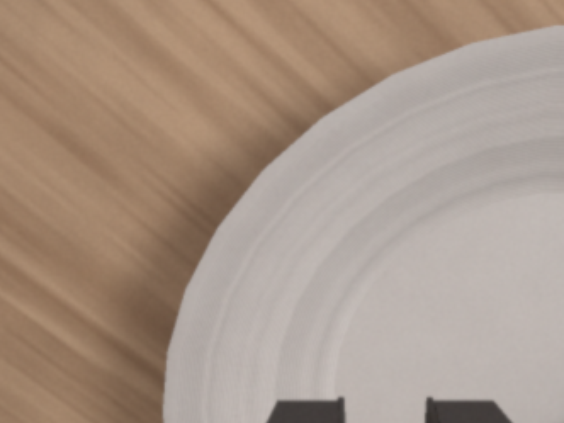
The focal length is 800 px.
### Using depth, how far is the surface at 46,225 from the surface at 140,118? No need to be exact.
4 cm

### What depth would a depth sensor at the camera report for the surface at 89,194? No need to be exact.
22 cm

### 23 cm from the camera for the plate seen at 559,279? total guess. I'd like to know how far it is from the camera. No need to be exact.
21 cm

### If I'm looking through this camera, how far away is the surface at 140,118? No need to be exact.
21 cm

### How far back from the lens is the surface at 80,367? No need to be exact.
23 cm

